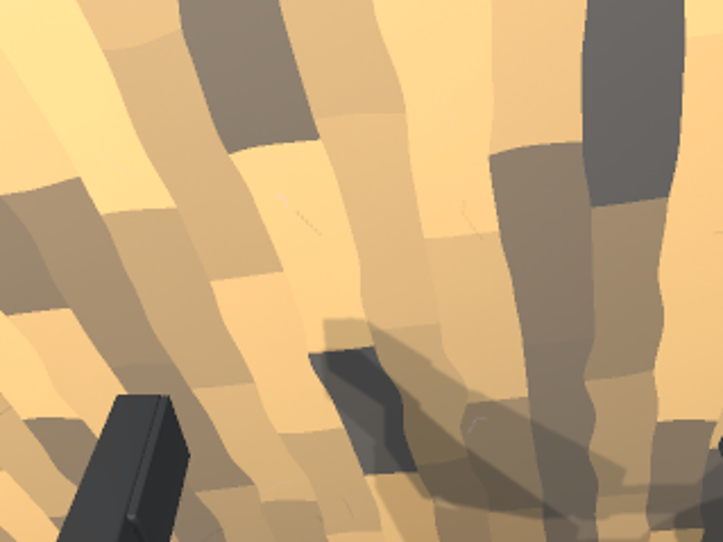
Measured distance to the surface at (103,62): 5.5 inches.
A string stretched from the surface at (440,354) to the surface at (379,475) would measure 2.2 inches.
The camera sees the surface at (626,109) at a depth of 5.5 inches.
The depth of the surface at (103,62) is 5.5 inches.
